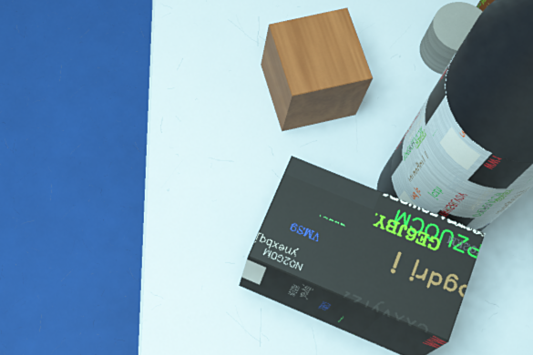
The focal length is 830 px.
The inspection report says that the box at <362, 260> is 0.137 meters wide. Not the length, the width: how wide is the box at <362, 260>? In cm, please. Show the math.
Real span = 13.7 cm (your figure)
No estimate is needed, so the answer is 13.7 cm.
